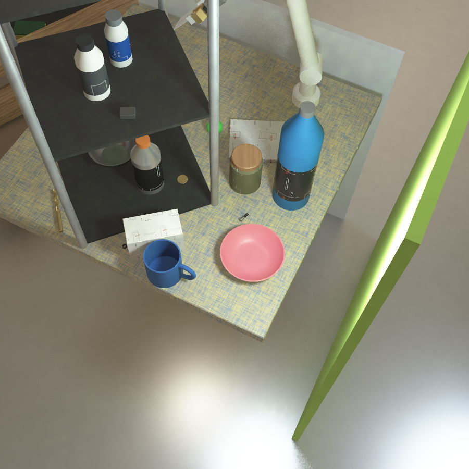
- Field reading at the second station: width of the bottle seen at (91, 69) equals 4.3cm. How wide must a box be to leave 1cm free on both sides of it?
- 6.3cm
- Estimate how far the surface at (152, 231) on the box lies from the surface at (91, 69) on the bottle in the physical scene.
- about 32.4cm
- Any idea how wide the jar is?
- about 6.3cm
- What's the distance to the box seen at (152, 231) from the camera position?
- about 114.4cm
